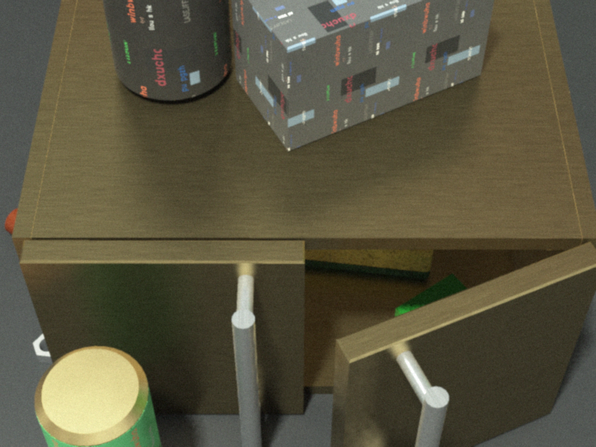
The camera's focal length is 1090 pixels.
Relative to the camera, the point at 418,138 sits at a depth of 57.8 cm.
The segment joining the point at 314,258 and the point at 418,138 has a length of 14.7 cm.
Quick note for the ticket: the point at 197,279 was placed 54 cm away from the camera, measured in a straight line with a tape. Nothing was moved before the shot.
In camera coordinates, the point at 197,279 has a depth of 54 cm.
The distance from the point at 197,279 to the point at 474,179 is 15.2 cm.
